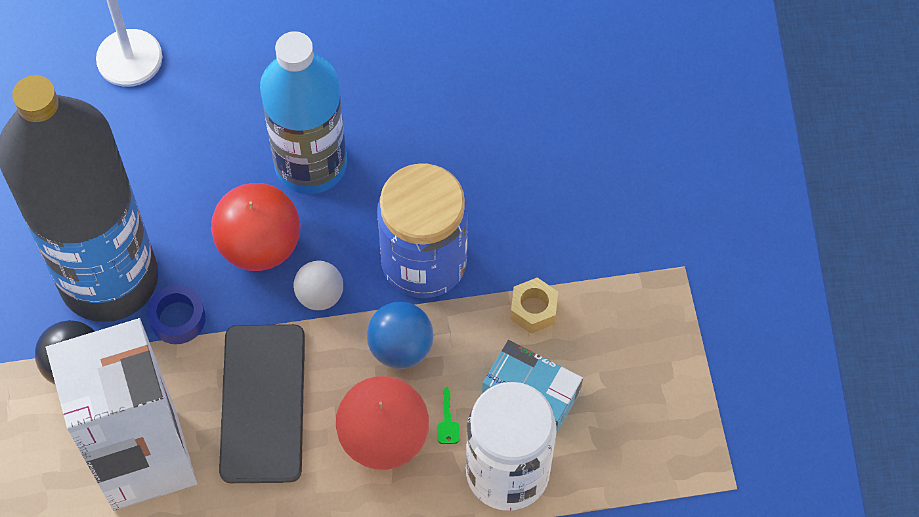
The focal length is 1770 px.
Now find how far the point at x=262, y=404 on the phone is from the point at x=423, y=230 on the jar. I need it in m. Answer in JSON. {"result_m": 0.21}
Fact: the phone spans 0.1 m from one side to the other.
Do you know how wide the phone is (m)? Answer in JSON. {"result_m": 0.1}
